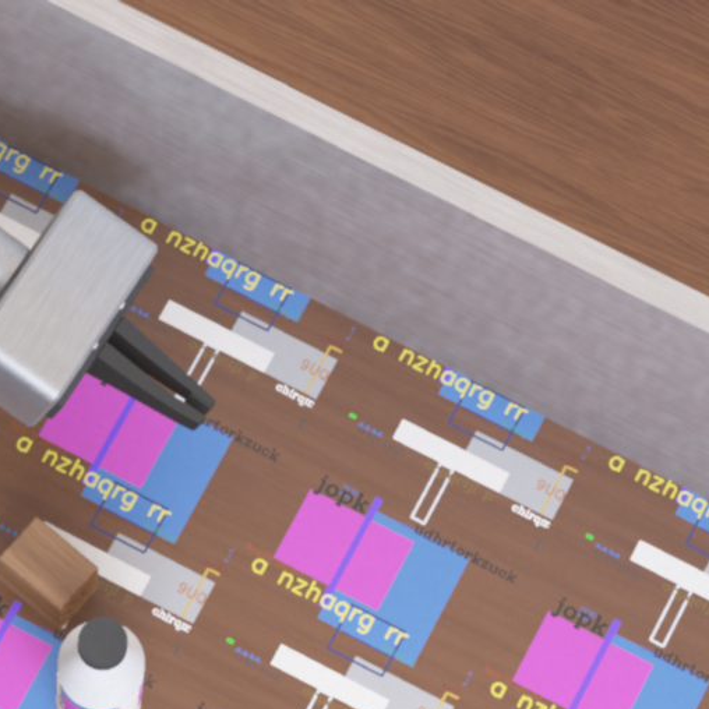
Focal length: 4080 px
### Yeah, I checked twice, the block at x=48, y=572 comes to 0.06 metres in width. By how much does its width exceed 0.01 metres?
0.05 metres

